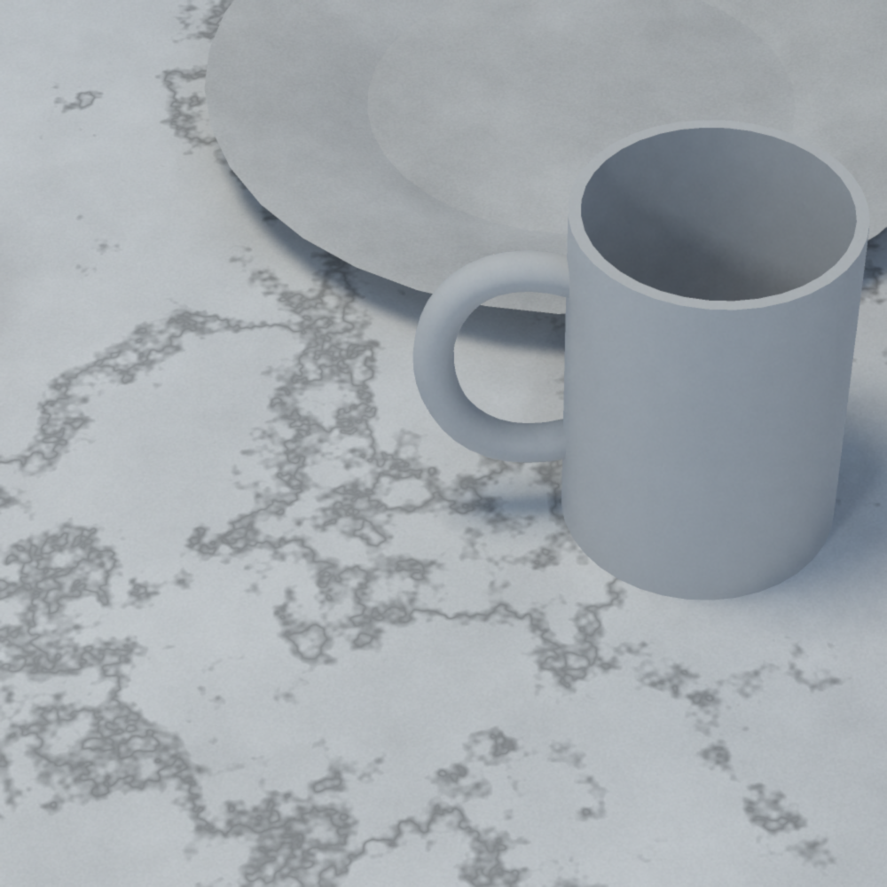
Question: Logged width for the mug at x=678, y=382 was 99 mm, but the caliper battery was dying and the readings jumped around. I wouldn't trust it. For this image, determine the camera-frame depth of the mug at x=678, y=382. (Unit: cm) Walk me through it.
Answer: True size ≈ 10.3 cm
Edge pixels: (418, 324), (850, 377)
Size in the image = √((850 - 418)² + (377 - 324)²) = 435 px
Focal length ≈ 2660 px
Depth = focal length · true size / size in the image = 2660 · 10.3 / 435 = 63.0 cm
